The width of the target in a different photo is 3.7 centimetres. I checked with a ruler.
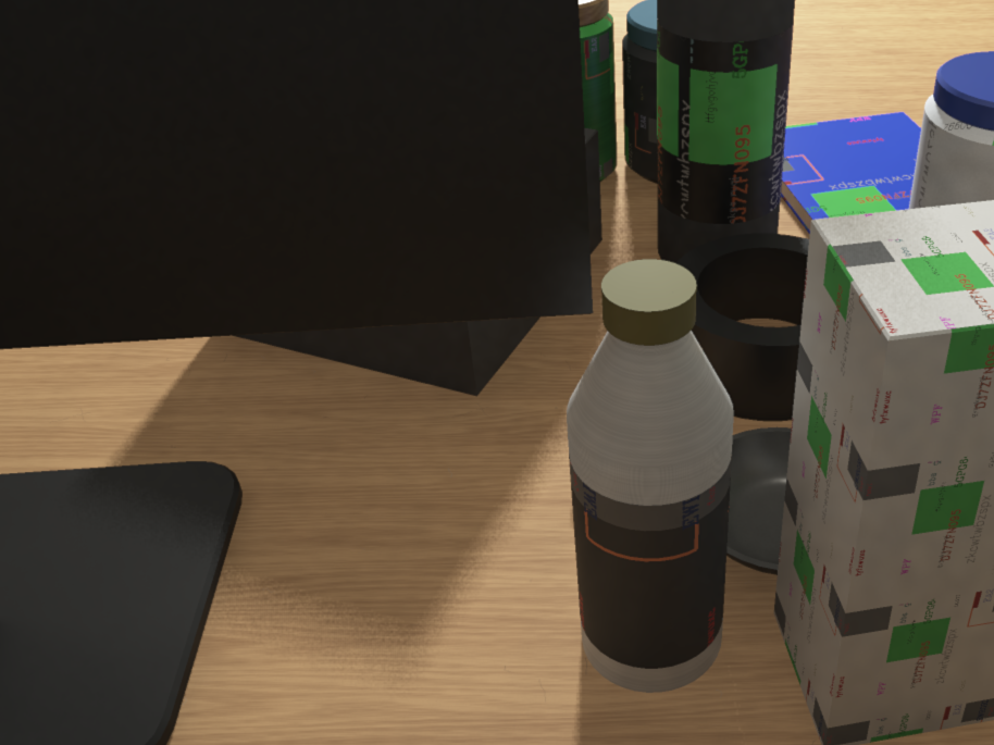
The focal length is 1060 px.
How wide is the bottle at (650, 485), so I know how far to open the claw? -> 5.5 centimetres
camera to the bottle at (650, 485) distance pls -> 34.7 centimetres
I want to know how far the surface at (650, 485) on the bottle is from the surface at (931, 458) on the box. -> 9.1 centimetres
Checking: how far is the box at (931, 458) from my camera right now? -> 30.9 centimetres
